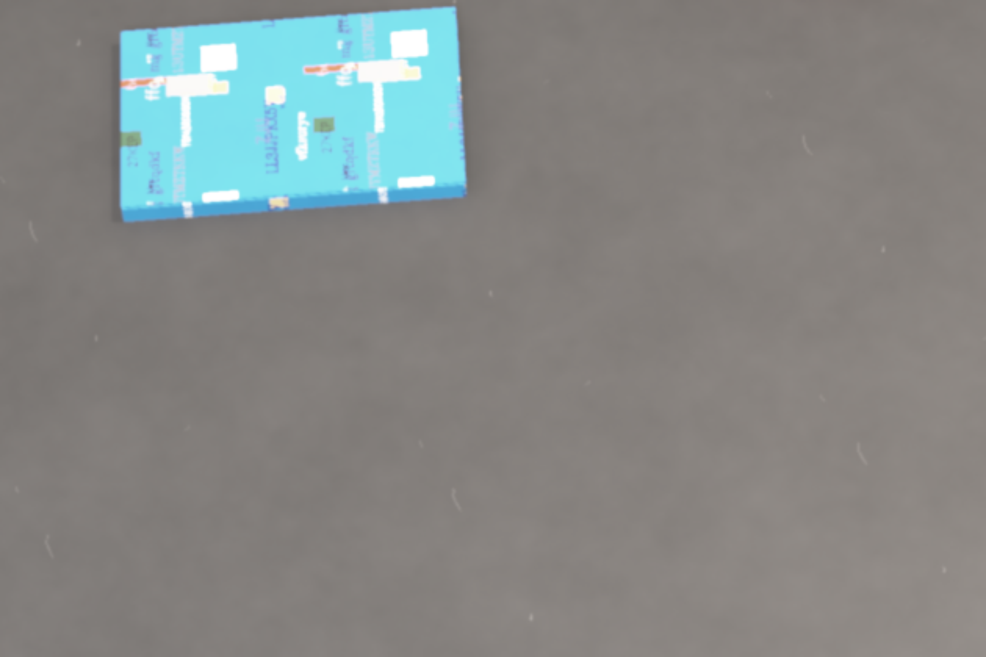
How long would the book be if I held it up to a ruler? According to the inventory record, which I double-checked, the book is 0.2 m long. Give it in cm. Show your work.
Real size: about 20.0 cm (as stated)
There's nothing to calculate: the length is 20.0 cm.
